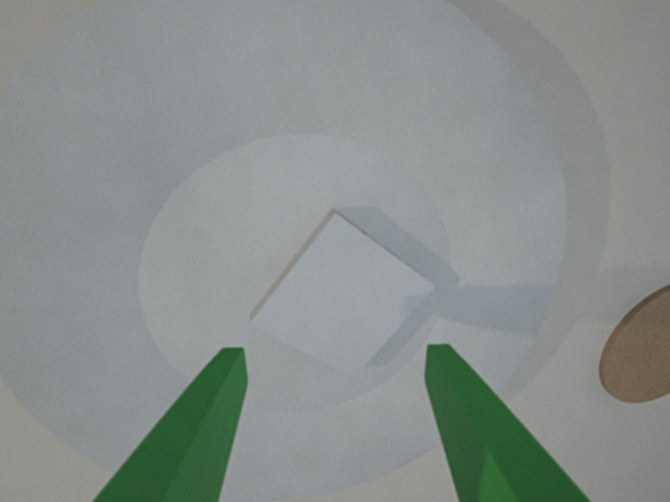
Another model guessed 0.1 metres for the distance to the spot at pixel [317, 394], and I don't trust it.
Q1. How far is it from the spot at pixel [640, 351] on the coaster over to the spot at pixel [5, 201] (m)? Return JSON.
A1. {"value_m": 0.34}

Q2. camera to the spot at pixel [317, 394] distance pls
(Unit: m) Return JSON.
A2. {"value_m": 0.19}

